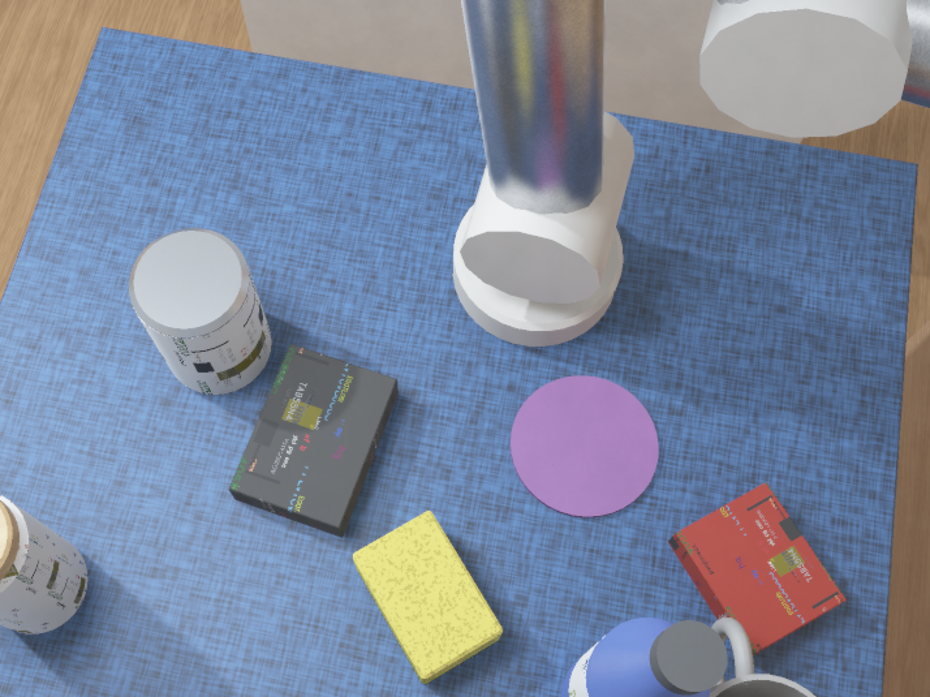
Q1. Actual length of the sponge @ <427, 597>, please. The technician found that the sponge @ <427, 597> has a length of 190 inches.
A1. It looks closer to 3.5 inches, so I'd double-check that 190 inches.

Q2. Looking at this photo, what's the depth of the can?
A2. about 26.3 inches

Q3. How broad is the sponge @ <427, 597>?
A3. about 2.2 inches

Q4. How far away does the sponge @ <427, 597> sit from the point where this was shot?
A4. about 26.6 inches

